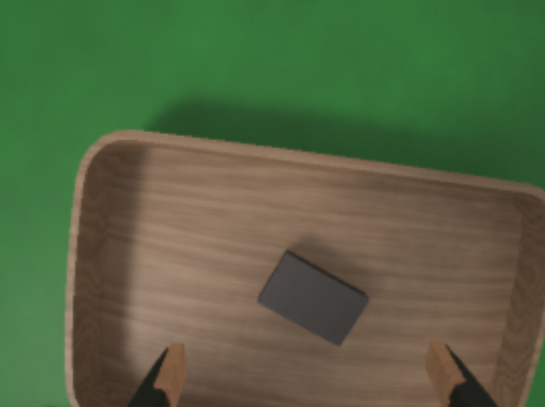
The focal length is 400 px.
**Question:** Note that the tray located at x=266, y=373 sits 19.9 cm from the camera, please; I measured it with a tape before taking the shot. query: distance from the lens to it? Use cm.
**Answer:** 19.9 centimeters.

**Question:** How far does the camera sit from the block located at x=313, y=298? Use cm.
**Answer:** 18.2 centimeters.

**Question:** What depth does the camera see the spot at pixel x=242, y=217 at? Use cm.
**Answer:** 19.8 centimeters.

